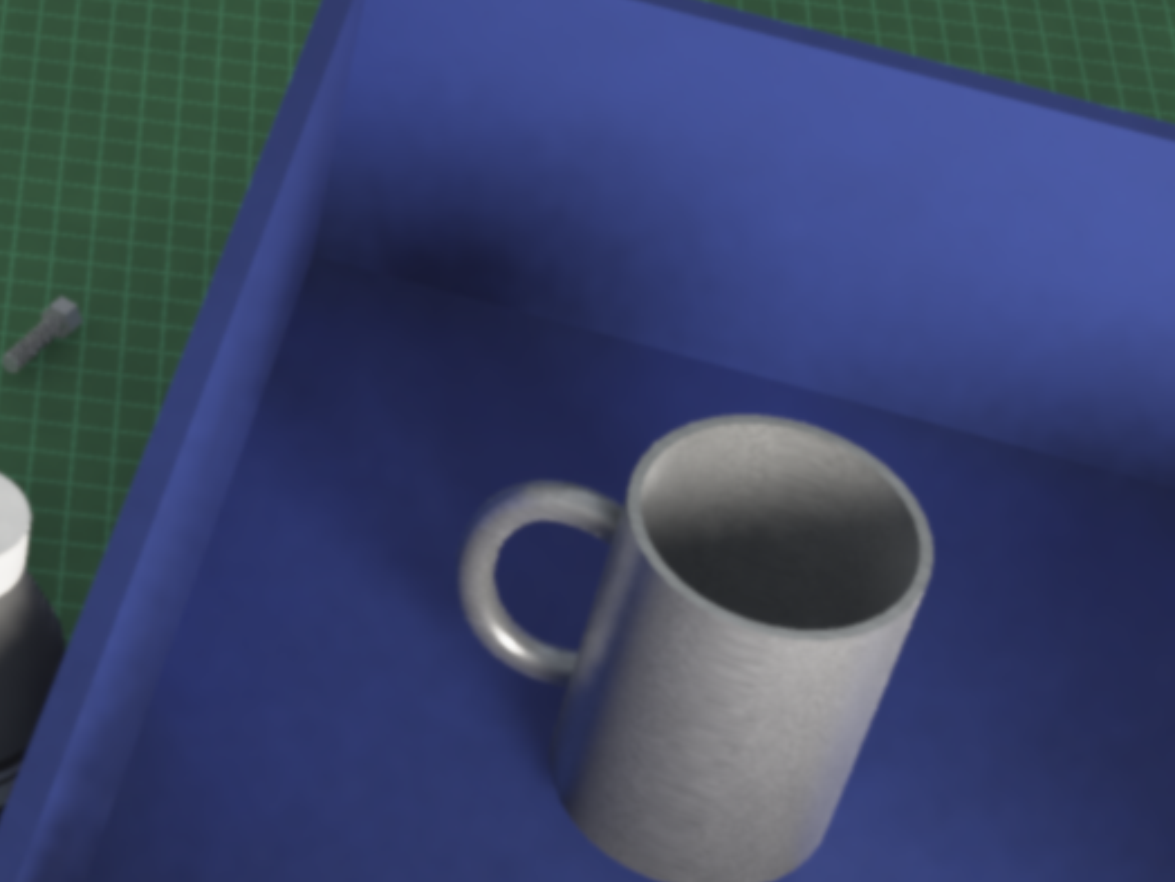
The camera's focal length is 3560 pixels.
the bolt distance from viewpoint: 100 cm
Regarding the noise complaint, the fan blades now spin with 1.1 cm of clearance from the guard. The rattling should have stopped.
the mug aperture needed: 11 cm
